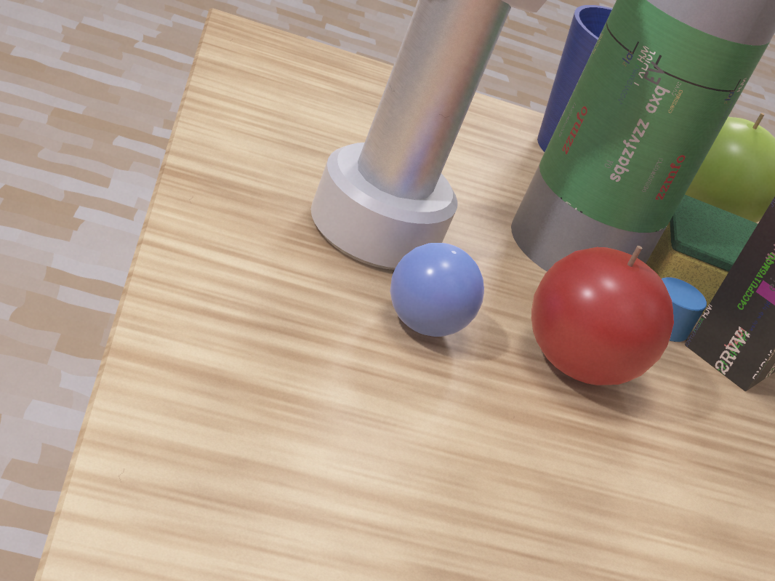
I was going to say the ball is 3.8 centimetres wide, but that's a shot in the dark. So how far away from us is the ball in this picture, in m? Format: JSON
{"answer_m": 0.53}

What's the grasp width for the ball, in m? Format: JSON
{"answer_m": 0.042}

